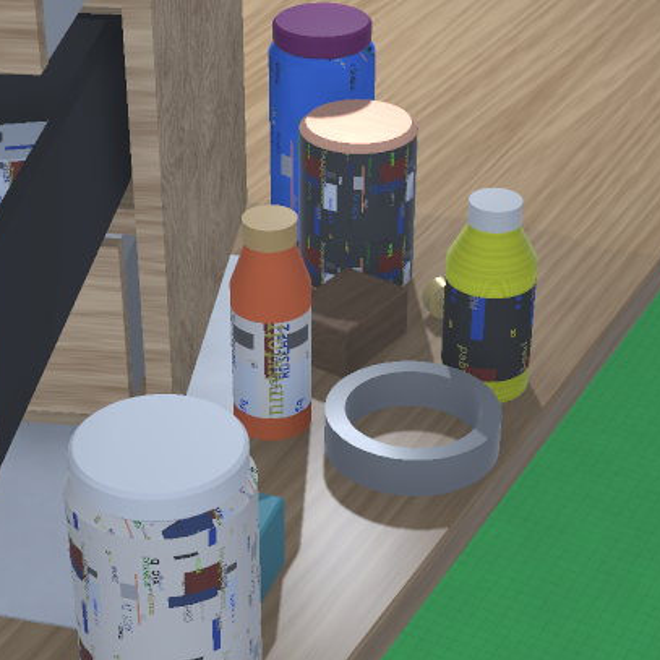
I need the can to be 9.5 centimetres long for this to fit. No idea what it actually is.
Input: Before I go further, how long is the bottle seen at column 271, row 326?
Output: 13.5 centimetres.
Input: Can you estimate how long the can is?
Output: 10.8 centimetres.
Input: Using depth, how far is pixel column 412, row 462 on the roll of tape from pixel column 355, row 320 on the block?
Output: 13.2 centimetres.
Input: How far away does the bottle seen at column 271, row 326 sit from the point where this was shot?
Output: 90.5 centimetres.
